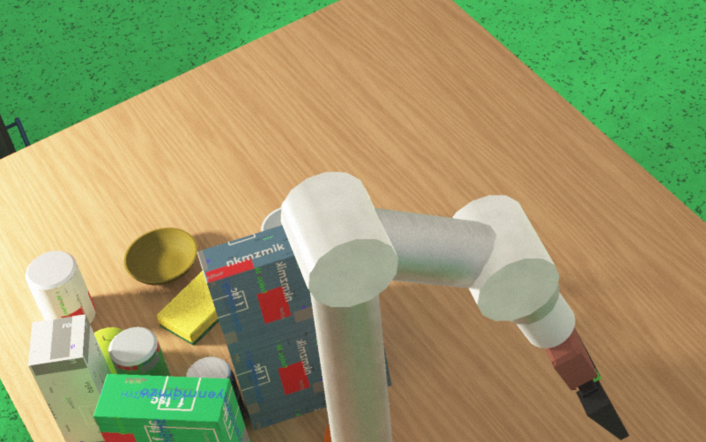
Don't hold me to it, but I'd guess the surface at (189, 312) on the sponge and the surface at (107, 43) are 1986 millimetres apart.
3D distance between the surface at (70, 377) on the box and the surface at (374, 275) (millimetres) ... 743
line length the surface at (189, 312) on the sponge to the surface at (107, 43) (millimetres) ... 2116
